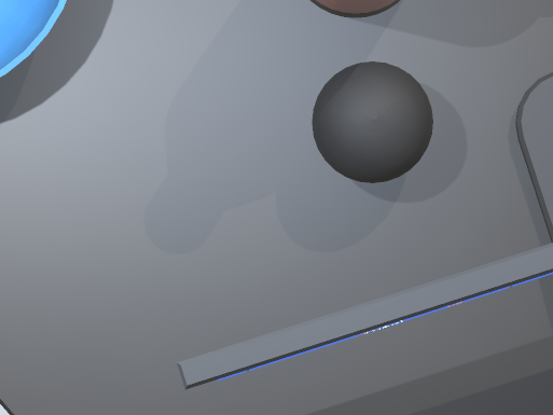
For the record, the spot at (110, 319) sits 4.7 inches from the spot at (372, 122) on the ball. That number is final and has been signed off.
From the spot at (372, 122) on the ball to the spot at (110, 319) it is 4.7 inches.
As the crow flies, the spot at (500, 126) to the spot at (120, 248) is 5.5 inches.
